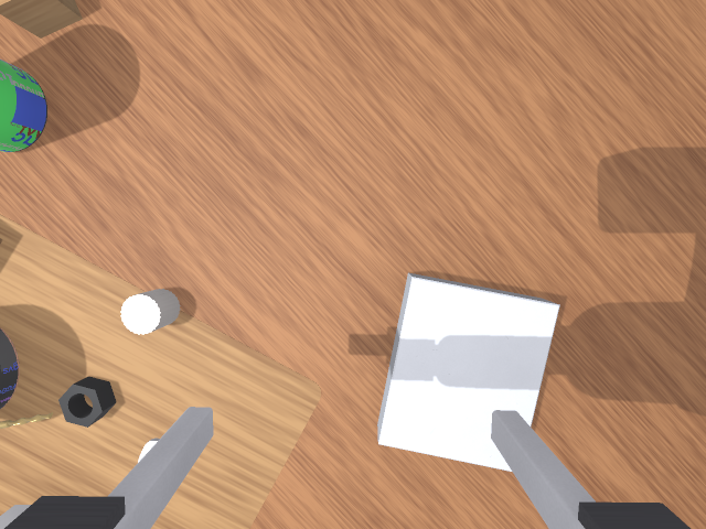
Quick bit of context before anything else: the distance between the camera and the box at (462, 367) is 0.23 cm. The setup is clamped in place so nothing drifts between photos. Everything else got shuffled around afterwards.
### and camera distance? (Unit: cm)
I think there's been a mix-up: it looks like 21.1 cm, not 0.23 cm.

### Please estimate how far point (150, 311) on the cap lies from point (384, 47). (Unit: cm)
About 21.1 cm

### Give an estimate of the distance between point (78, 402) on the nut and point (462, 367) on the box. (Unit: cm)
About 24.8 cm

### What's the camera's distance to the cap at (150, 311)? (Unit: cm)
About 21.9 cm

